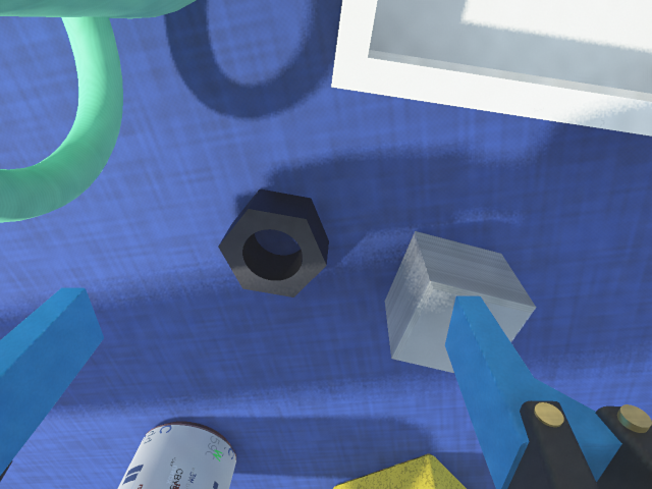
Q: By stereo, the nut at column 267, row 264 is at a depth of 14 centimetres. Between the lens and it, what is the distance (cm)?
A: 14
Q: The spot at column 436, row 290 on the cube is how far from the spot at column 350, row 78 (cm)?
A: 6.3
